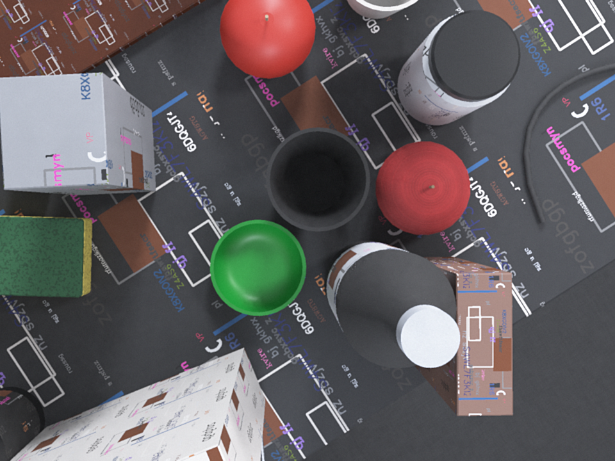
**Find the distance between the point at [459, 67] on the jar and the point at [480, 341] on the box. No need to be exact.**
19 cm

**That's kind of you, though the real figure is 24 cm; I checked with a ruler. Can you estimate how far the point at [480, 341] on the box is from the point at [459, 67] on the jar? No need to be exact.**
24 cm

